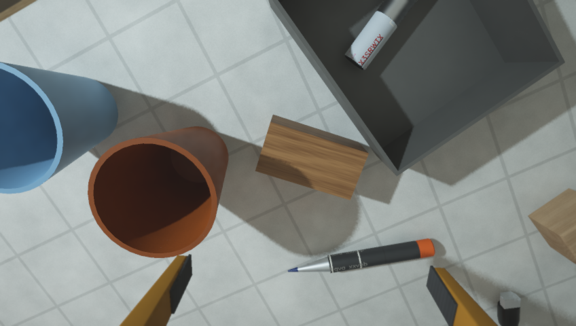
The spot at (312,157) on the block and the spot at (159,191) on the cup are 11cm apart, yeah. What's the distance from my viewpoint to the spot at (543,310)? 31.2cm
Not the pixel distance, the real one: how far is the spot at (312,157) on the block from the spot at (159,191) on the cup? 11cm
